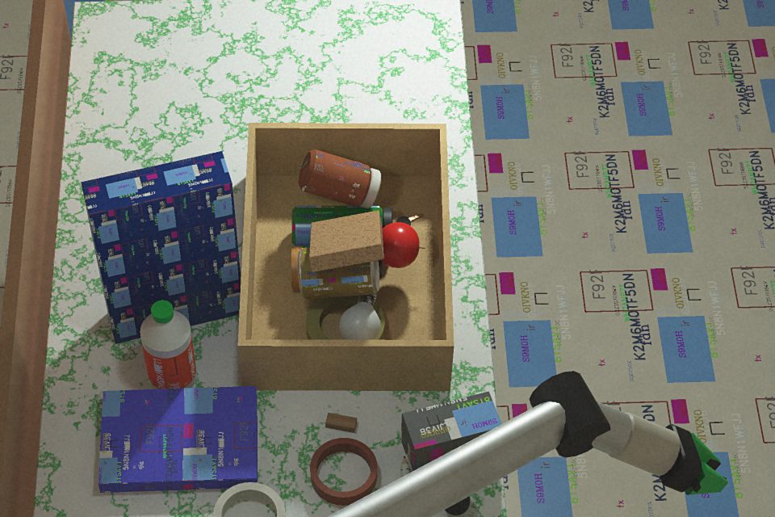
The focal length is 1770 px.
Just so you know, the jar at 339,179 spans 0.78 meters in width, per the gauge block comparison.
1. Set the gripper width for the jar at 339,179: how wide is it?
I think there's been a mix-up: it looks like 0.06 meters, not 0.78 meters.
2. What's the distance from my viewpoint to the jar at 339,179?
2.61 meters.
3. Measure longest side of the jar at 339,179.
0.12 meters.
